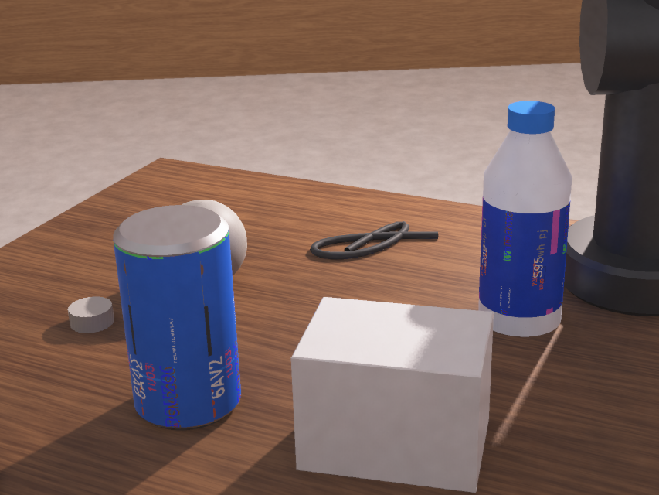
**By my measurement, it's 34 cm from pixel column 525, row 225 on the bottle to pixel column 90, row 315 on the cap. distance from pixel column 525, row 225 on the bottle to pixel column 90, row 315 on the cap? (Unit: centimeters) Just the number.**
34

